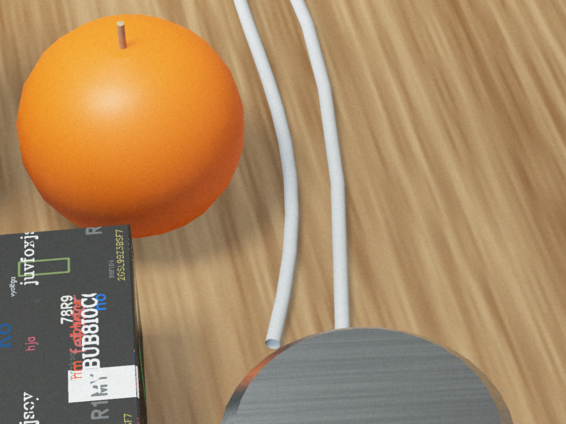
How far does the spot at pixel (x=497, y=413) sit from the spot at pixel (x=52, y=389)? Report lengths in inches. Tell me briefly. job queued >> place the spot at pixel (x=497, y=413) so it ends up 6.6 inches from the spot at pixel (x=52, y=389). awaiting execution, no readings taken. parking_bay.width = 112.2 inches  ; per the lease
About 5.6 inches, straight-line.
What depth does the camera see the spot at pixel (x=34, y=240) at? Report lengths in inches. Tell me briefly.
Approximately 22.4 inches.
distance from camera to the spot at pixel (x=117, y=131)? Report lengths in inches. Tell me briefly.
Looks like 23.3 inches.
